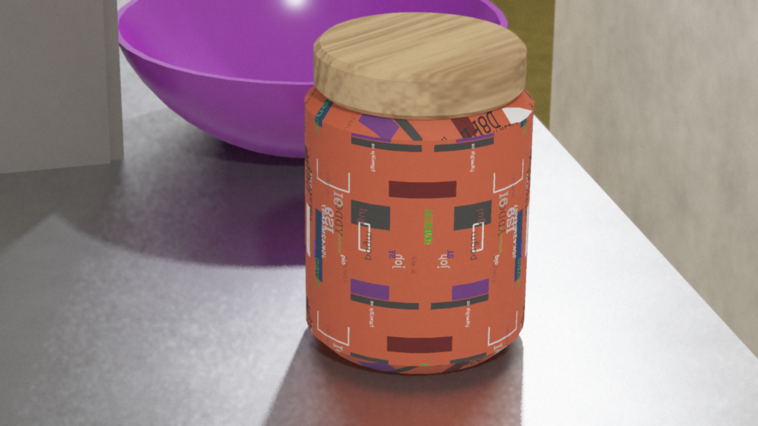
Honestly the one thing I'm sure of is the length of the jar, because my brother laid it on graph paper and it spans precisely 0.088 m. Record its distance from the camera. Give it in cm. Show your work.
True size = 8.8 cm, as given
Edge pixels: (419, 12), (419, 373)
Apparent size = 373 − 12 = 361 px
Focal length ≈ 1910 px
Depth = focal length × true size / apparent size = 1910 × 8.8 / 361 = 46.6 cm
